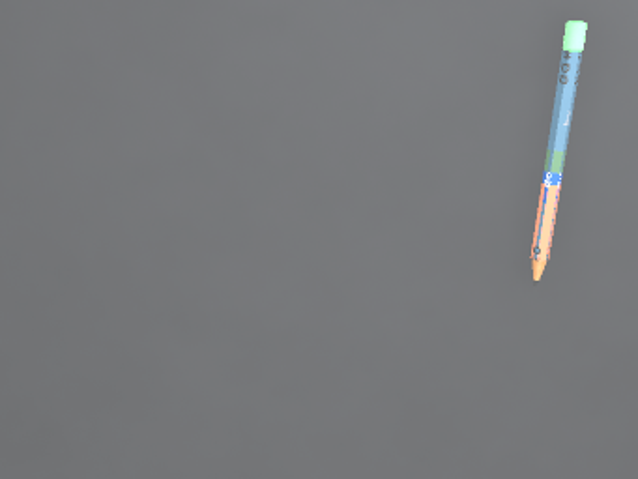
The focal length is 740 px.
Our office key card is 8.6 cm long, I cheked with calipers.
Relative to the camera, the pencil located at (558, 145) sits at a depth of 37.3 cm.
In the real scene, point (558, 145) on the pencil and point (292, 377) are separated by 19.9 cm, point to point.
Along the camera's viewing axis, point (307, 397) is 43.9 cm out.
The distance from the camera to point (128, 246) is 42.2 cm.
